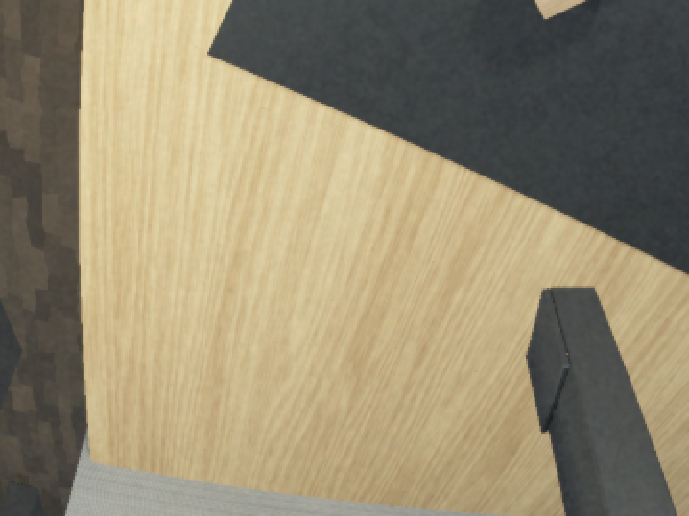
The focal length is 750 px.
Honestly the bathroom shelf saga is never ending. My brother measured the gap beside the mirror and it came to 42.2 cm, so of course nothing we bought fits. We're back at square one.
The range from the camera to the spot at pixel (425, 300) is 47.8 cm.
